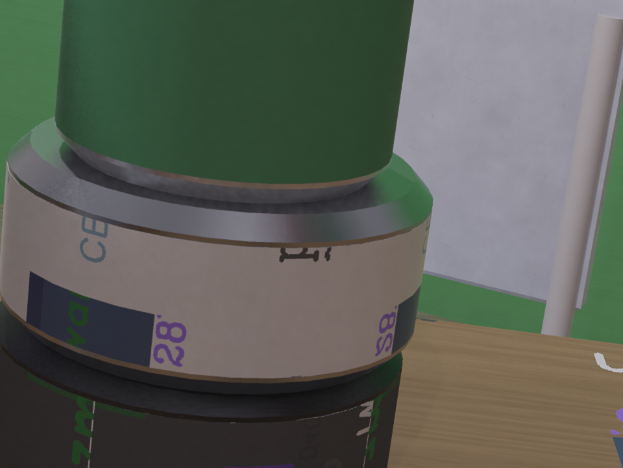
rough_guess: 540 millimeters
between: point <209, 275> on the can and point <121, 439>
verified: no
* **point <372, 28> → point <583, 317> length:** 2775 millimeters
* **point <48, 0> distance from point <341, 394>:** 3066 millimeters
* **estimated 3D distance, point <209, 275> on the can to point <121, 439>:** 38 millimeters
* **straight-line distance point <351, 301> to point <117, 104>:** 56 millimeters
